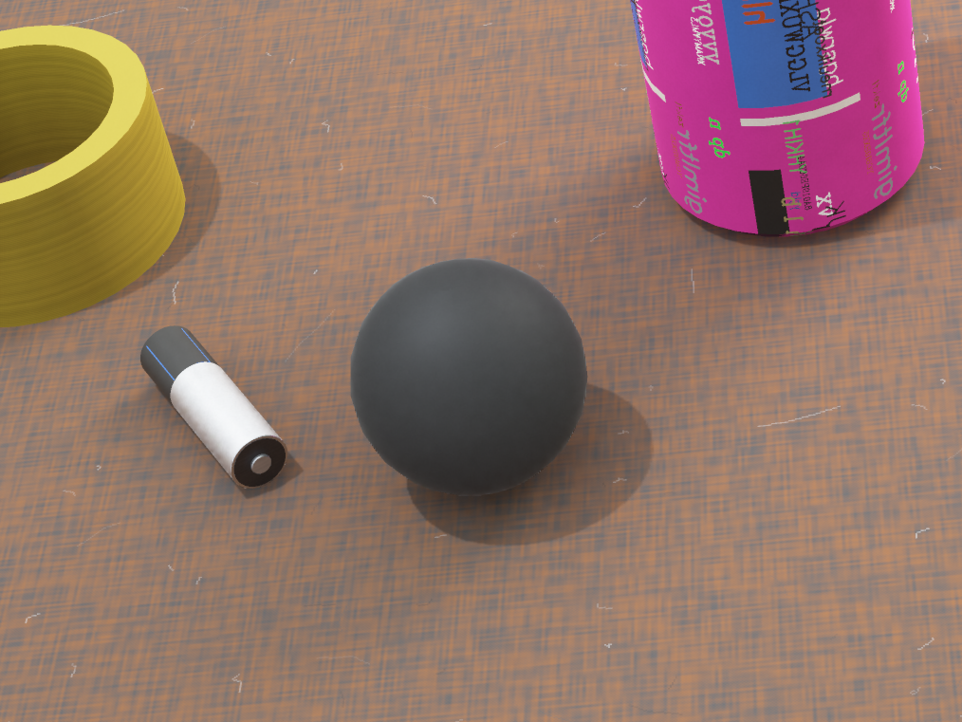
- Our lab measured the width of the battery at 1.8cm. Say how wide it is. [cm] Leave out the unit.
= 1.8
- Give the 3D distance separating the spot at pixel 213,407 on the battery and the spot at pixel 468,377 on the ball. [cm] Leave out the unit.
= 10.3
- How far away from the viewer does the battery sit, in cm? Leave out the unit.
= 82.4
